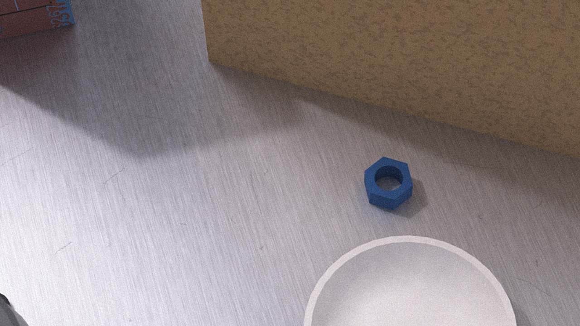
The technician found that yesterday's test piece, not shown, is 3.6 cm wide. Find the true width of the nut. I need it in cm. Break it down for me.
Depth ≈ 58.9 cm
Endpoints: (364, 176), (412, 190)
Size in pixels = √((412 − 364)² + (190 − 176)²) = 50 px
Focal length ≈ 1350 px
Actual size = depth × size in pixels / focal length = 58.9 × 50 / 1350 = 2.2 cm
